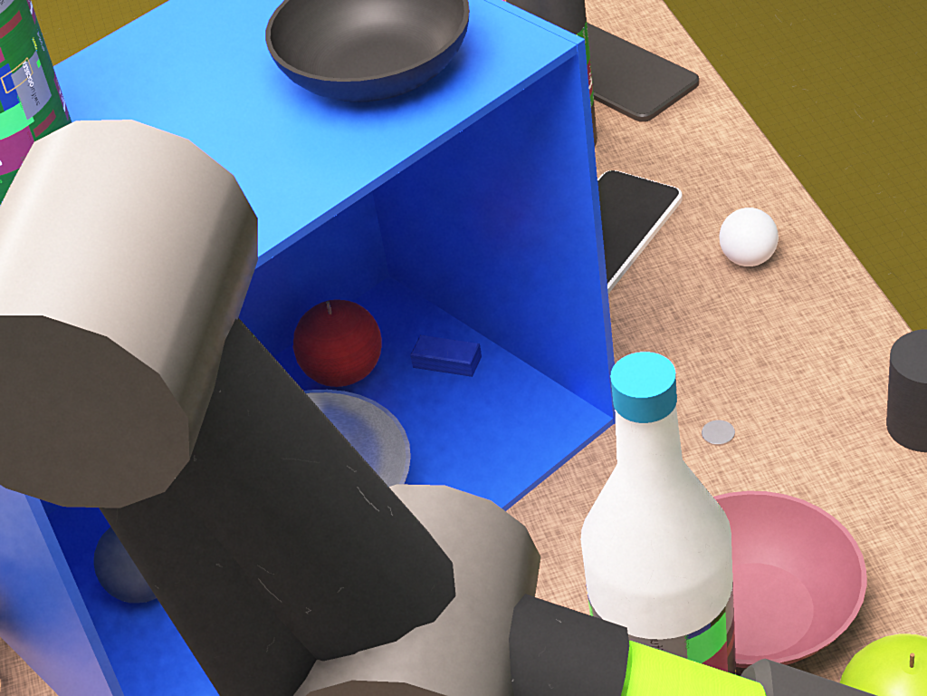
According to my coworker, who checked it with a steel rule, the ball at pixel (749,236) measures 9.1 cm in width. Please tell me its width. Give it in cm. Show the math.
Actual size = 9.1 cm (your figure)
So the width is 9.1 cm.
